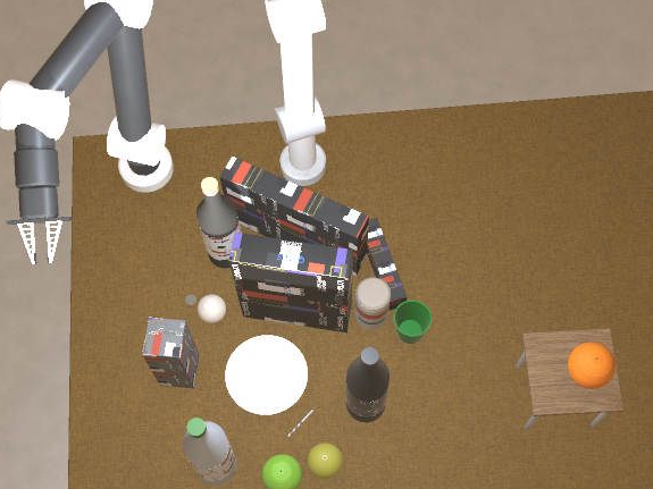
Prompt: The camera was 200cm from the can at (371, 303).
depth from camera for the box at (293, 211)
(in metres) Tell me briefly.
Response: 2.01 meters from the camera.

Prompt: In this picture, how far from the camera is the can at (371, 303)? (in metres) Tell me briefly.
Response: It's 2 meters.

